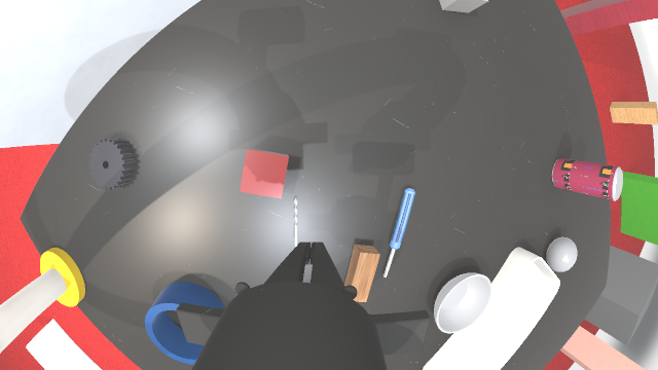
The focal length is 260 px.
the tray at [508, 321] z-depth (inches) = 15
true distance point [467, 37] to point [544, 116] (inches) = 8
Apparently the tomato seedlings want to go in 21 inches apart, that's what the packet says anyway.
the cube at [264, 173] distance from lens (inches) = 9
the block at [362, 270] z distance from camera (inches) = 11
